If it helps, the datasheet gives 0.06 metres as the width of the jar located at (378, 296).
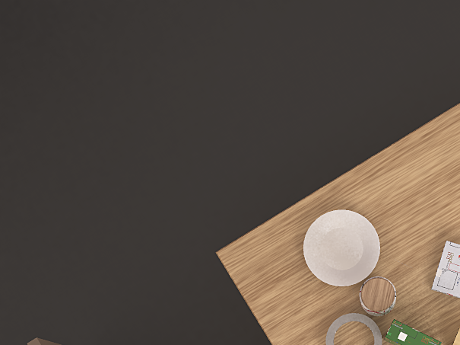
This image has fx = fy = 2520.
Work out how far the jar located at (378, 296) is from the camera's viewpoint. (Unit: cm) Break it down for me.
Real span = 6.0 cm, as given
Endpoints: (360, 296), (395, 296)
Span in the image = 395 - 360 = 35 px
Depth = focal length × real span / span in the image = 2520 × 6.0 / 35 = 432.0 cm
